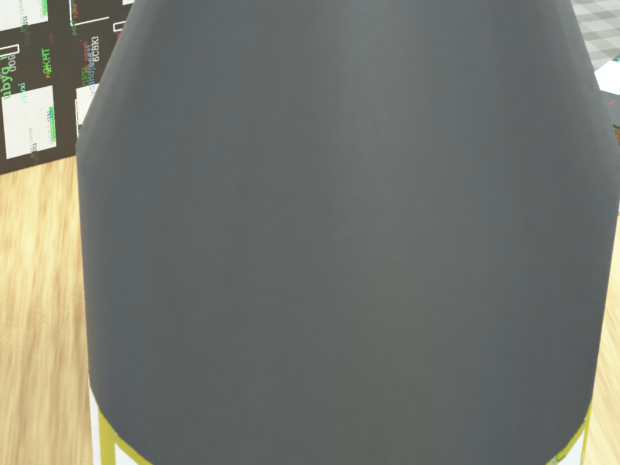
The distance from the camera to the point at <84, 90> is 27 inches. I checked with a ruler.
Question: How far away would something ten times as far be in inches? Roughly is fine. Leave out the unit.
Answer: 270

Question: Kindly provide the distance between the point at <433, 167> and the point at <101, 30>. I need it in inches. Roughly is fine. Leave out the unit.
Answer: 19

